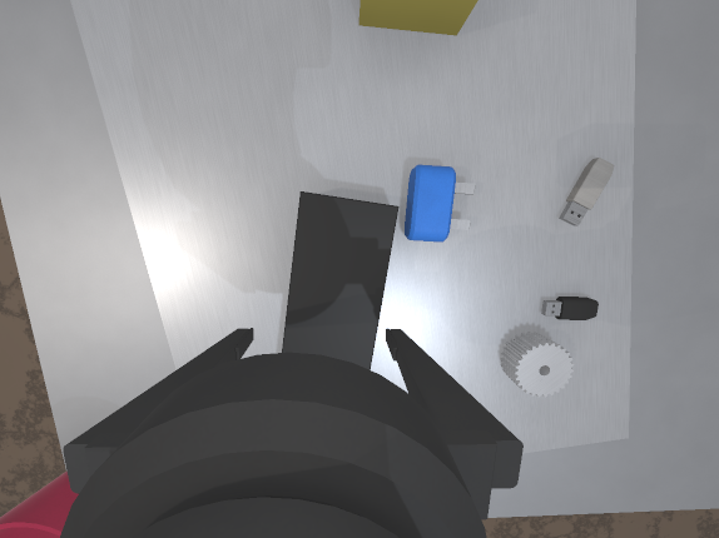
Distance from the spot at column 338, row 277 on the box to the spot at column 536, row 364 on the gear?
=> 145 millimeters
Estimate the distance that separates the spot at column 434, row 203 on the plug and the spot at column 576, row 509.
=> 282 millimeters
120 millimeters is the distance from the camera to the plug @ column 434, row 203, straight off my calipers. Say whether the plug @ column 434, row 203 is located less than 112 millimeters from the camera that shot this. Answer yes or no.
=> no
